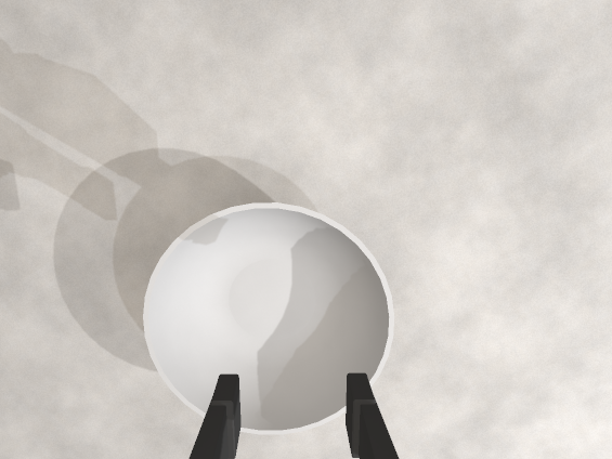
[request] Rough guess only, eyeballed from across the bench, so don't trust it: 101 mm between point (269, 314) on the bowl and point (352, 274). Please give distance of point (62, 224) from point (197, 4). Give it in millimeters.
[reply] About 158 mm
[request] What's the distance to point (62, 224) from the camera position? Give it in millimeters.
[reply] About 256 mm
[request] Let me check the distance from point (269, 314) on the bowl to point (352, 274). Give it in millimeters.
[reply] About 63 mm
